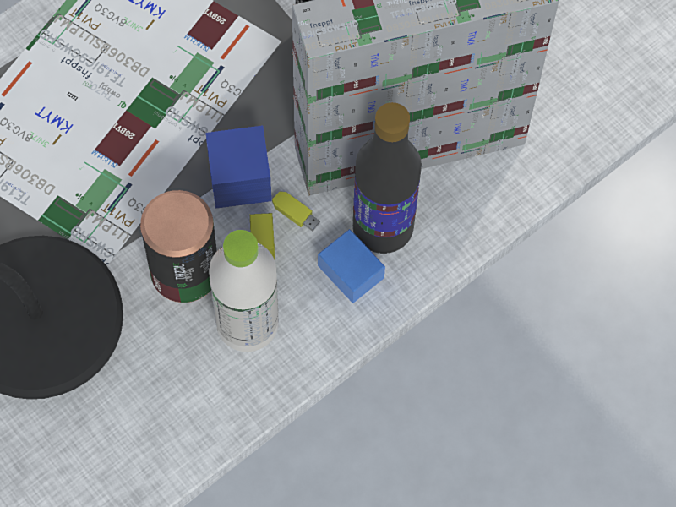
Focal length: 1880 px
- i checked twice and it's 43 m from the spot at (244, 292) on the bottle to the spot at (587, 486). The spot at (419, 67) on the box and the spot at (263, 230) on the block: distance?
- 0.25 m
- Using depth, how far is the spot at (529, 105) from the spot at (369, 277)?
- 0.22 m
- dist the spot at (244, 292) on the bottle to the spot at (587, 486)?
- That 43 m doesn't fit this picture. I'd estimate 0.87 m.
